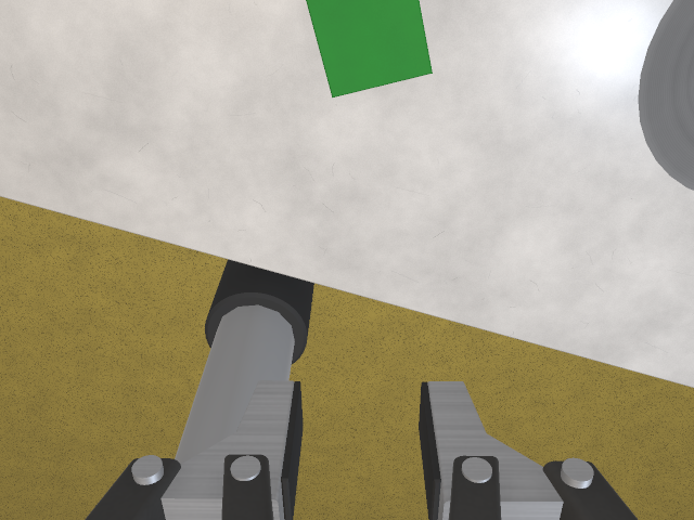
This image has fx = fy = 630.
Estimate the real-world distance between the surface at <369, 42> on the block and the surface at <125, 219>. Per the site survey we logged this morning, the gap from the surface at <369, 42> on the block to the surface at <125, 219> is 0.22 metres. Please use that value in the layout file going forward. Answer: 0.22 metres.
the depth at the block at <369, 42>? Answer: About 0.32 metres.
